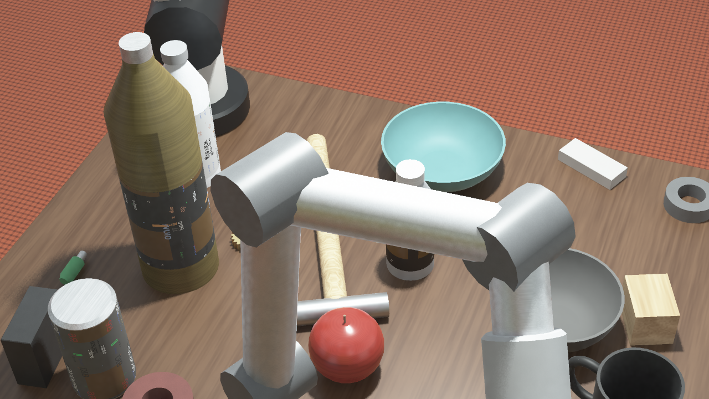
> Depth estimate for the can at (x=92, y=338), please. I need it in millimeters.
approximately 1081 millimetres
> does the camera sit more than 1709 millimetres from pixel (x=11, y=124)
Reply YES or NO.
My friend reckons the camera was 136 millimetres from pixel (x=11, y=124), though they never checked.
YES
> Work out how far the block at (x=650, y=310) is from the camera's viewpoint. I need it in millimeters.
approximately 1157 millimetres
